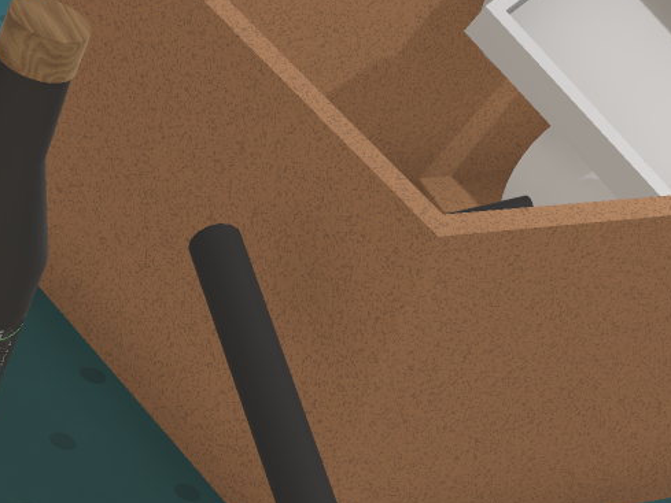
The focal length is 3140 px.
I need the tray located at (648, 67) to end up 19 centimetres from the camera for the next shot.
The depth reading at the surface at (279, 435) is 117.8 centimetres.
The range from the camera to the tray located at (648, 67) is 146.5 centimetres.
